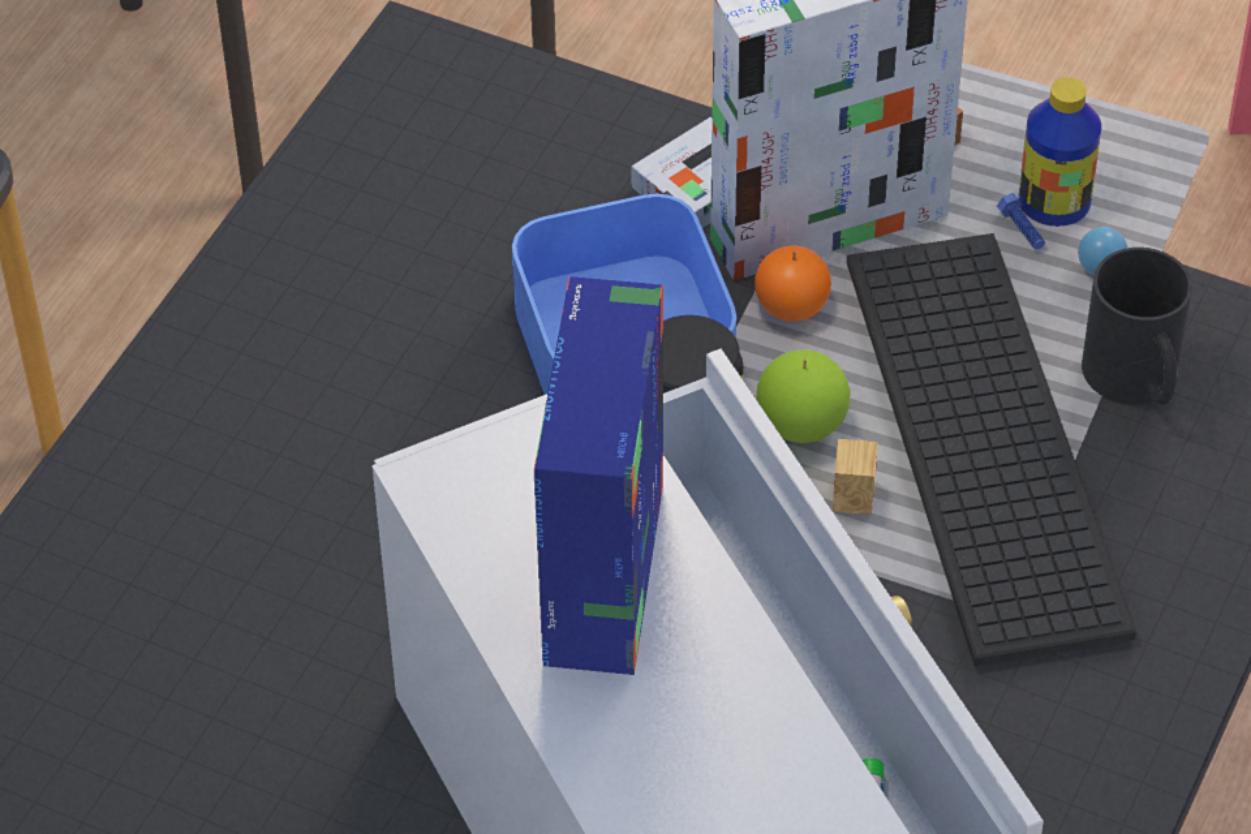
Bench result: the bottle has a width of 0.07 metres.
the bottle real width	0.07 metres
